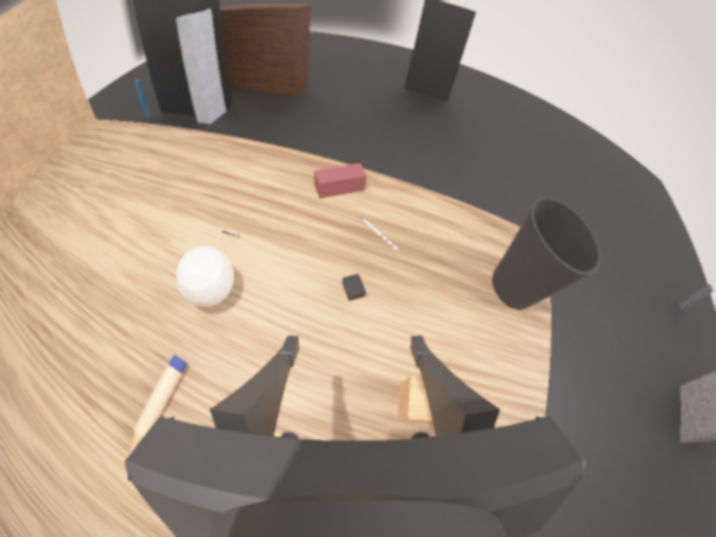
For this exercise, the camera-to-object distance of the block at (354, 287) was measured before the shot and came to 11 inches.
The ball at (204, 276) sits 8.8 inches from the camera.
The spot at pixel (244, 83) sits 84 inches from the camera.
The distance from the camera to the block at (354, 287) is 11 inches.
